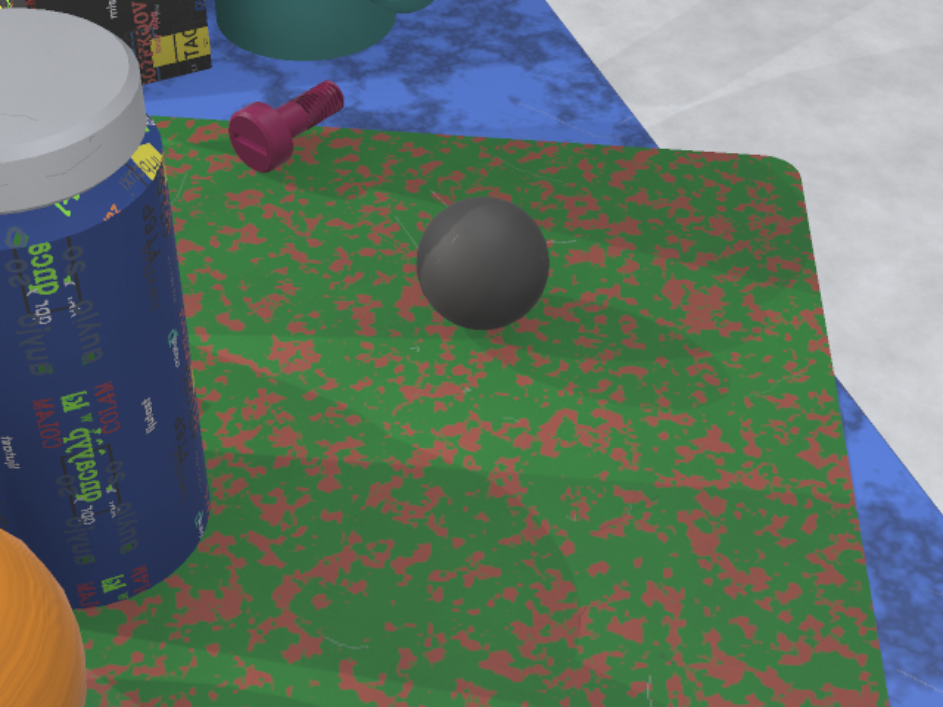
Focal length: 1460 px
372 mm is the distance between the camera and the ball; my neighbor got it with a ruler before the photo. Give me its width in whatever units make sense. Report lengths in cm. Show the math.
Distance = 37.2 cm (your figure)
Opposite edges: (417, 263), (548, 263)
Apparent size = 548 - 417 = 131 px
Physical size = distance * apparent size / focal length = 37.2 * 131 / 1460 = 3.3 cm
